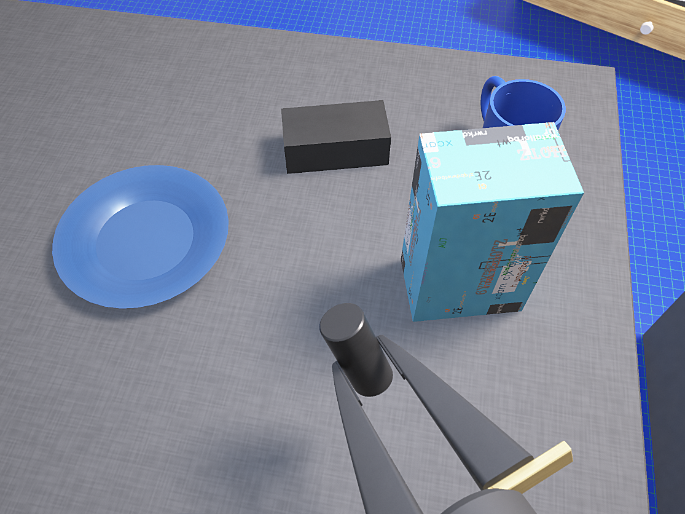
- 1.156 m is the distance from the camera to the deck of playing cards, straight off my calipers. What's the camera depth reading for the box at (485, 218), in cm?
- 41.6 centimetres.
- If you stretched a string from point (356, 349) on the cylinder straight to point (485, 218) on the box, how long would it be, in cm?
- 13.1 centimetres.
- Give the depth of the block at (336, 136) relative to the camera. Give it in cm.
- 60.5 centimetres.
